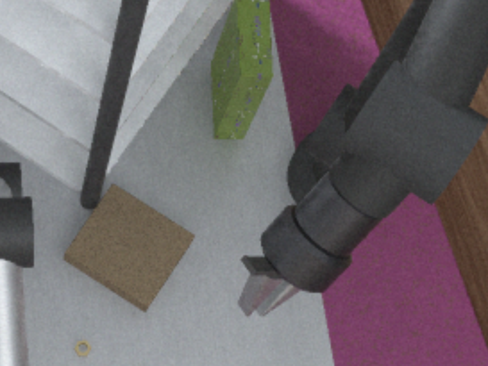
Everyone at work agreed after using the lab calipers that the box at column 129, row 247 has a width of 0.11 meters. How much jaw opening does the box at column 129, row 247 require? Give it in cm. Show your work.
Actual span = 11.0 cm (as stated)
There's nothing to calculate: the width is 11.0 cm.
